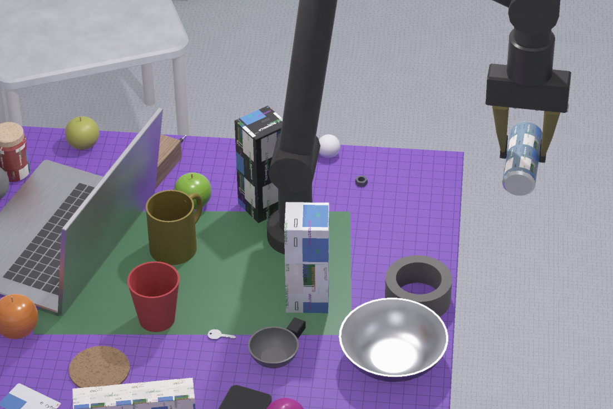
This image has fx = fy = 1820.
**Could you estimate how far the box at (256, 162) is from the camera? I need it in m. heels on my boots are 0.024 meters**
about 3.1 m

